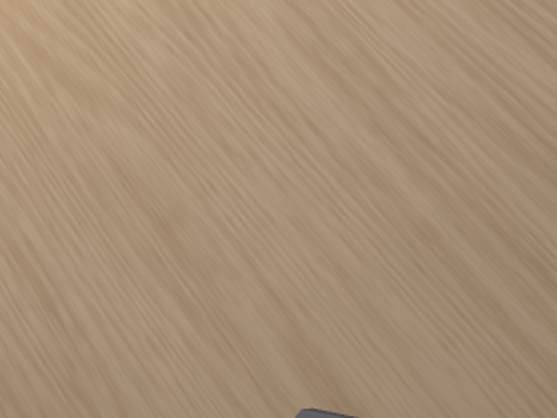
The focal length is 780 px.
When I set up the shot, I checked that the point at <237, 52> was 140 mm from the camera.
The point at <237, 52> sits 140 mm from the camera.
